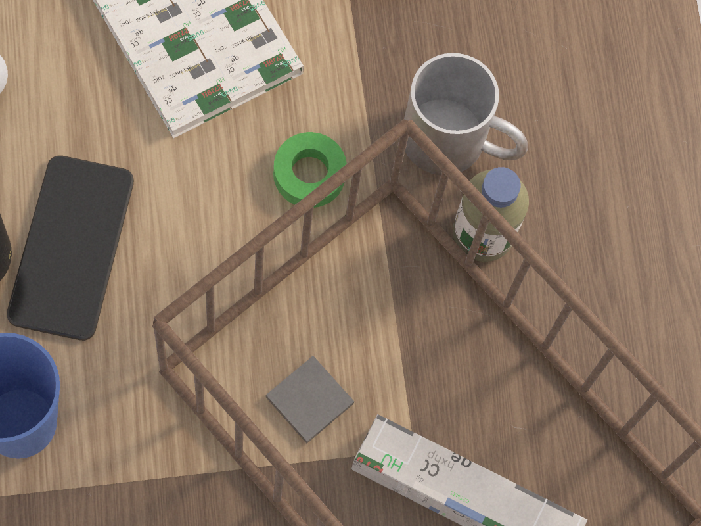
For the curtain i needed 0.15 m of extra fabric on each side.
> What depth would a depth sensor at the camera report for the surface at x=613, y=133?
1.58 m
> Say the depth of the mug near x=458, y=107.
1.58 m
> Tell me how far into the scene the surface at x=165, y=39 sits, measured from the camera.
1.56 m
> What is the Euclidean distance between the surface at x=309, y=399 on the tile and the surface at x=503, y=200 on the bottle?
0.23 m
